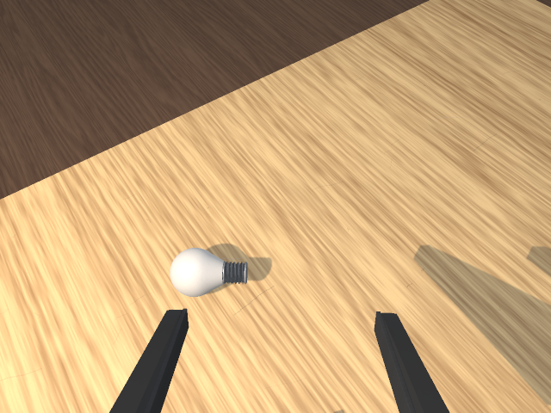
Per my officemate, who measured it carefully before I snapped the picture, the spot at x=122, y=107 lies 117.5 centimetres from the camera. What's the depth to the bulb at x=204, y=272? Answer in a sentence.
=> The depth at the bulb at x=204, y=272 is 24.6 centimetres.
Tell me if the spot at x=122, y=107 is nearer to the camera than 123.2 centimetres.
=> Yep.
